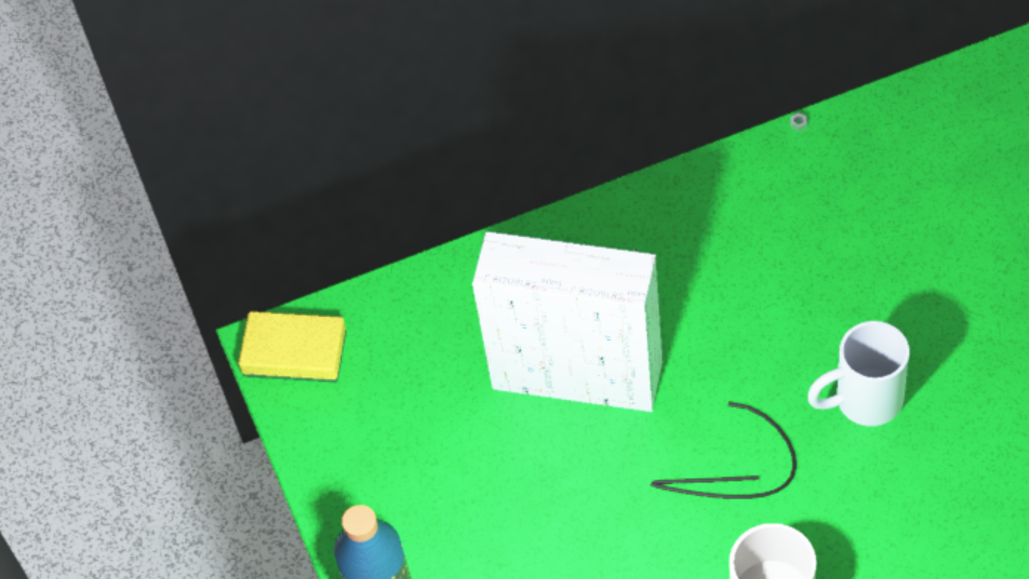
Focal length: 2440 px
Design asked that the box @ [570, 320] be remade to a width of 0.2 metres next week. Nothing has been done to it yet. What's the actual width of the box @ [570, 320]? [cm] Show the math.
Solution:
Distance ≈ 234.5 cm
Edges: (478, 309), (658, 333)
Size in pixels = √((658 − 478)² + (333 − 309)²) = 182 px
Physical size = distance × size in pixels / focal length = 234.5 × 182 / 2440 = 17.5 cm
